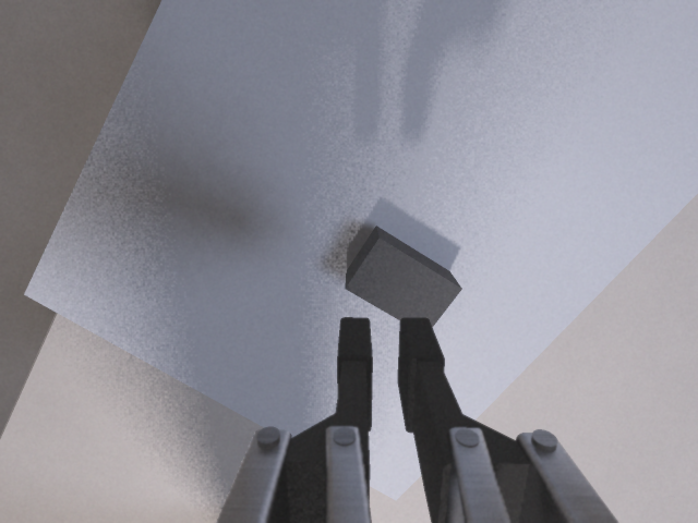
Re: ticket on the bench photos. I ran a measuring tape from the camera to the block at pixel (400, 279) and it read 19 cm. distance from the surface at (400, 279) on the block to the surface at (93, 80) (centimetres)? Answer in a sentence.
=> It comes to 89 cm.
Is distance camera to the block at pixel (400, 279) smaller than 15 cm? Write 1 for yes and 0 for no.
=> 0
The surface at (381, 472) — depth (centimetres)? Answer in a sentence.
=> It's 26 cm away.
